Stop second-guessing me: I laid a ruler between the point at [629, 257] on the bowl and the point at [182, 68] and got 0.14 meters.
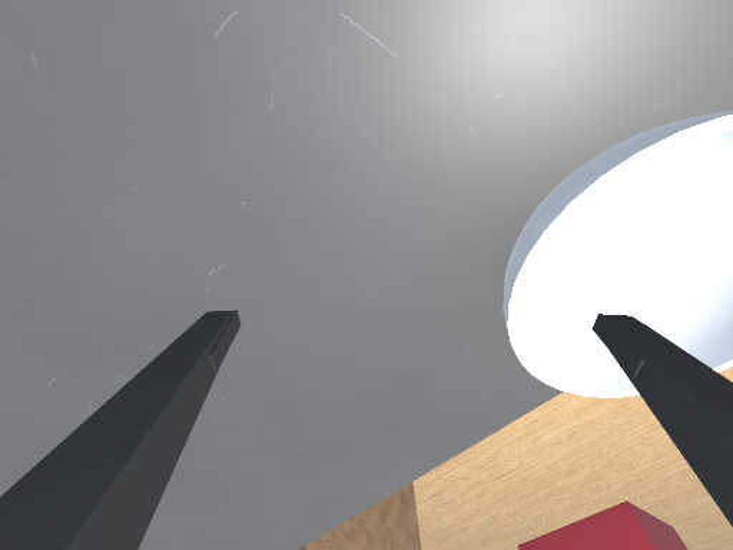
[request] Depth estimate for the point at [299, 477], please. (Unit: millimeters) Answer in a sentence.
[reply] It's 190 millimeters away.
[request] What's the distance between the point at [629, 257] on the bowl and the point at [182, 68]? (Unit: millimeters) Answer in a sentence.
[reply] It's 140 millimeters, as stated.
